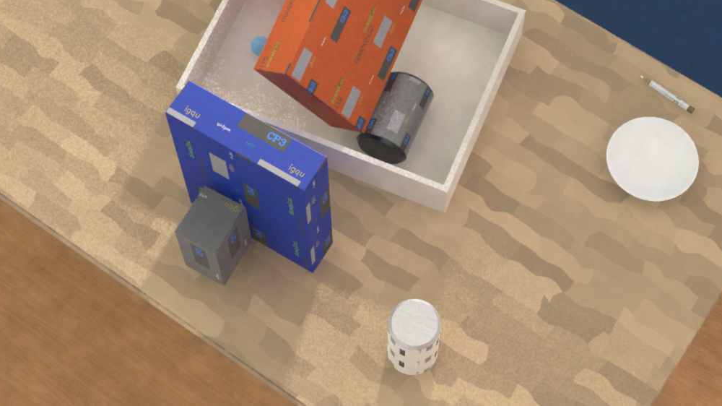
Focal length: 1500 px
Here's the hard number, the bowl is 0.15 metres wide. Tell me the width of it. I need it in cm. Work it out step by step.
Actual size = 15.0 cm (given)
So the width is 15.0 cm.
